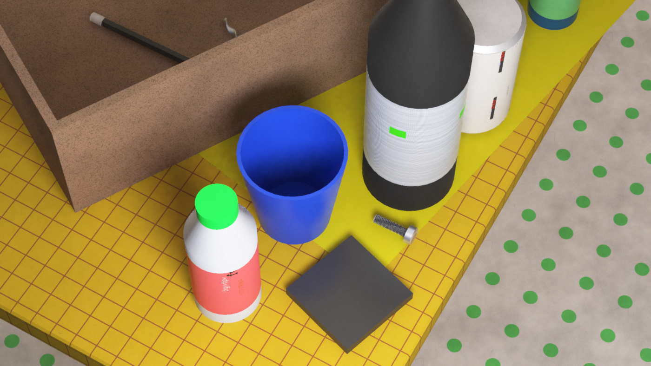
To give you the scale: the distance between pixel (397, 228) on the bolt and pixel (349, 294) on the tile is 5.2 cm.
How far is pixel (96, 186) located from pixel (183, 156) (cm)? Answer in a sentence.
Between pixel (96, 186) and pixel (183, 156), the distance is 5.9 cm.
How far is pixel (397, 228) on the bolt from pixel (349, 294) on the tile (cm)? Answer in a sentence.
The segment joining pixel (397, 228) on the bolt and pixel (349, 294) on the tile has a length of 5.2 cm.
